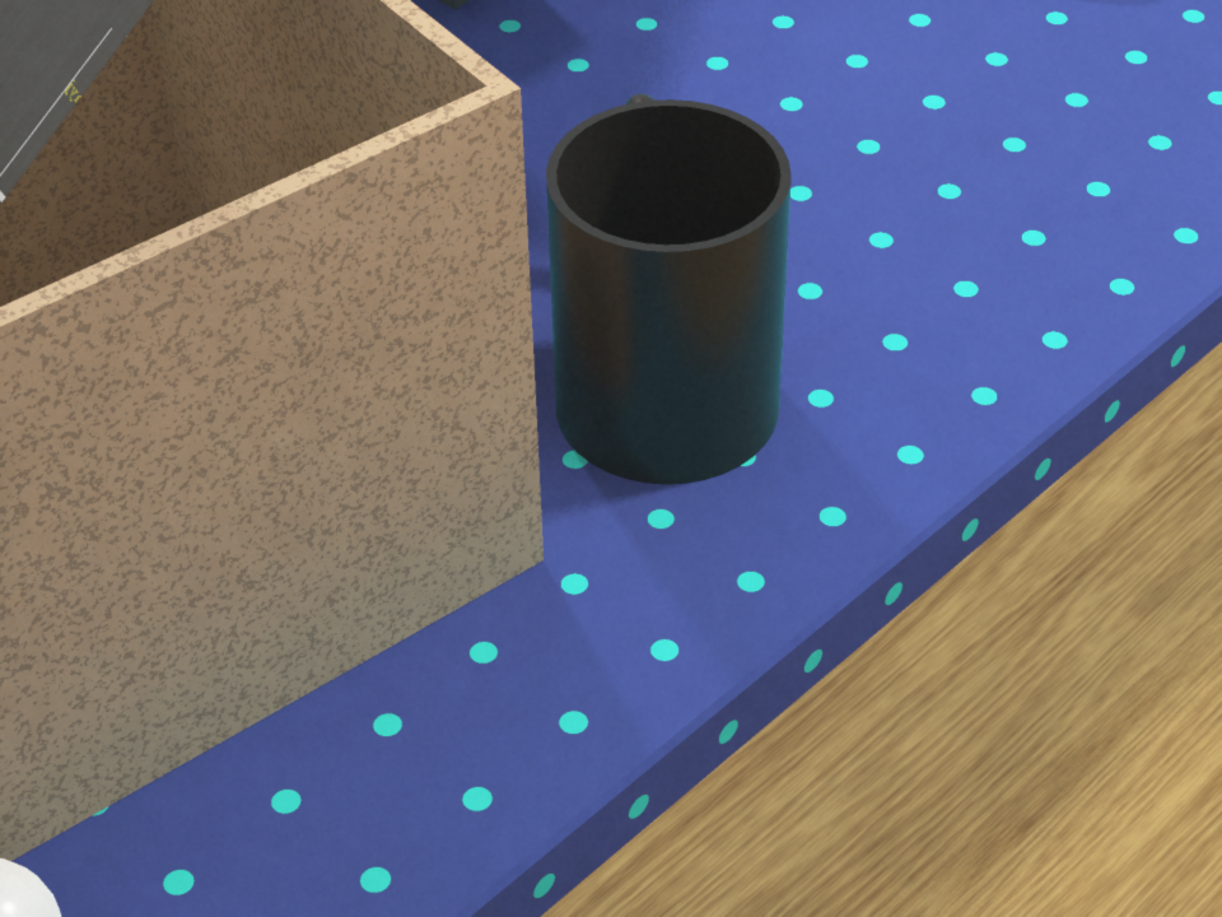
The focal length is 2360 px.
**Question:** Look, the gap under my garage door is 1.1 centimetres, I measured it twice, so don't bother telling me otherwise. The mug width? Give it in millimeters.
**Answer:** 68 mm.

